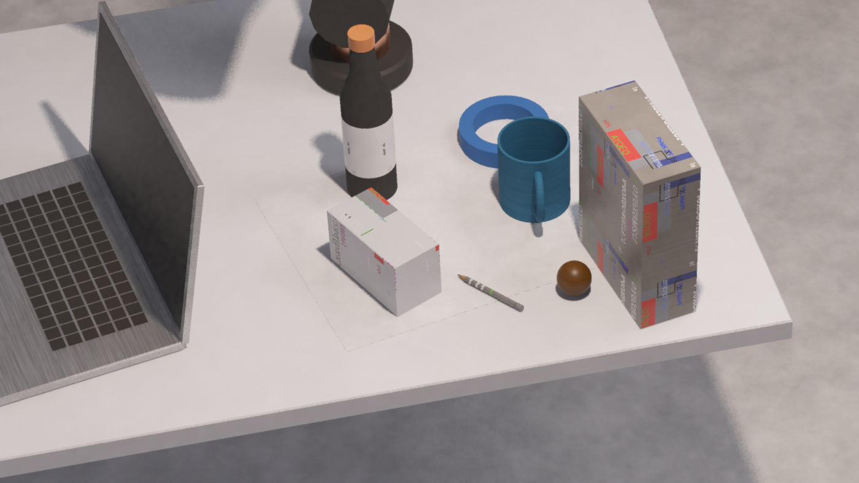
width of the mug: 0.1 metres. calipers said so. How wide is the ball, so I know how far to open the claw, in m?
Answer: 0.05 metres
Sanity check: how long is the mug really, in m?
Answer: 0.15 metres
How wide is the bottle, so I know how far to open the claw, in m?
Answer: 0.07 metres
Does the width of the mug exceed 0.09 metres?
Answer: yes
